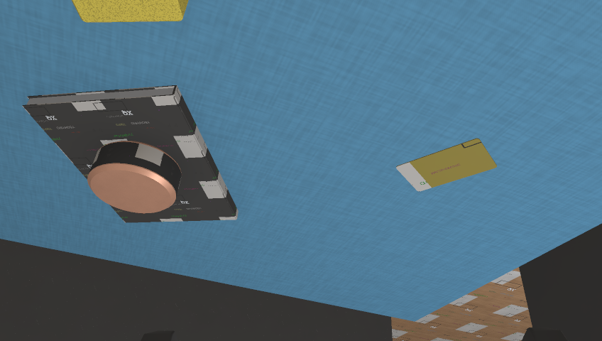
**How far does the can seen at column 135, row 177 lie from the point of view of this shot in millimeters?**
448 millimeters.

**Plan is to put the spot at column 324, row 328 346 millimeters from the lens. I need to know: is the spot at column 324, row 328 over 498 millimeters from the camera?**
Yes.

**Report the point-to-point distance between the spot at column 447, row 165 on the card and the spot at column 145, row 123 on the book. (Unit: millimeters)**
295 millimeters.

